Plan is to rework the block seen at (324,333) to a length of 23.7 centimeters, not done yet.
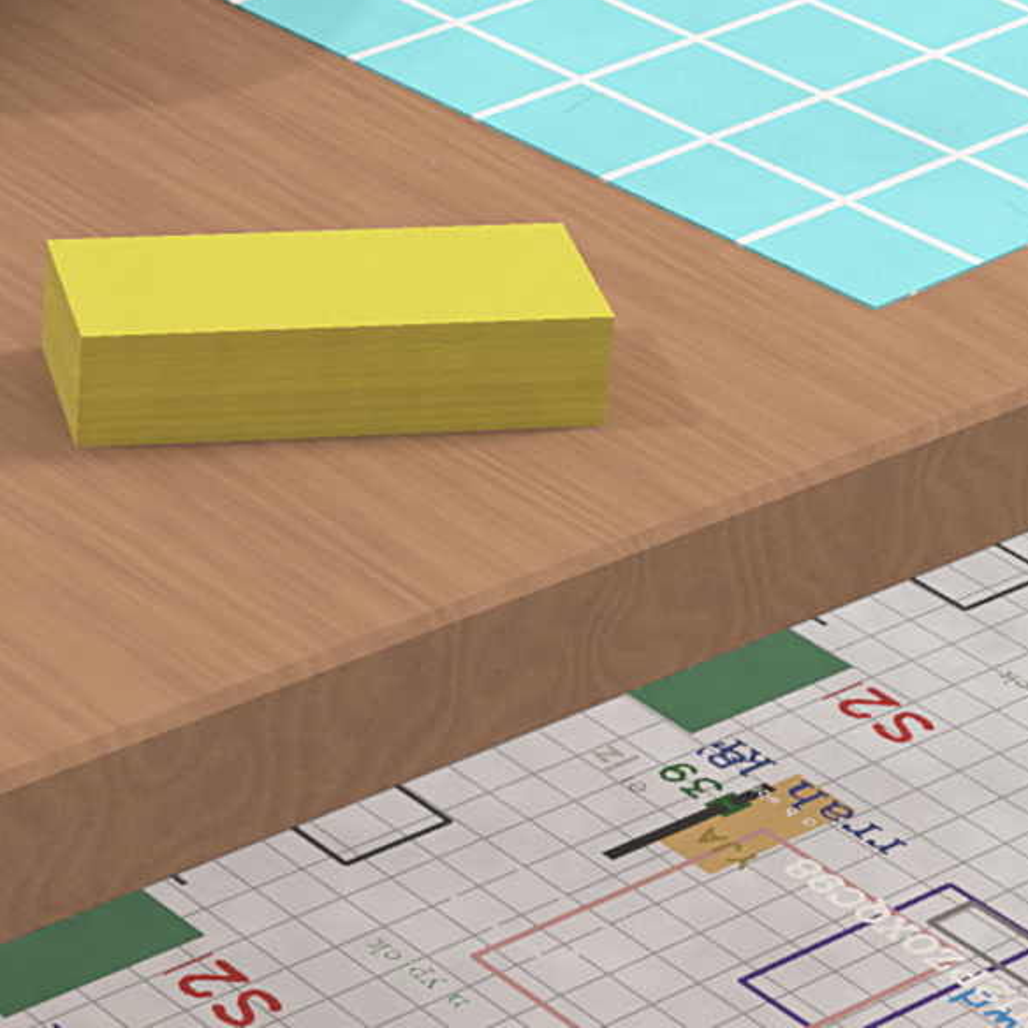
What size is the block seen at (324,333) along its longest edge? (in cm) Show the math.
Distance from the camera ~ 80.1 cm
Edges: (42, 344), (612, 324)
Apparent size = sqrt((612 - 42)**2 + (344 - 324)**2) = 570 px
Focal length ~ 5050 px
Physical size = distance from the camera * apparent size / focal length = 80.1 * 570 / 5050 = 9.0 cm
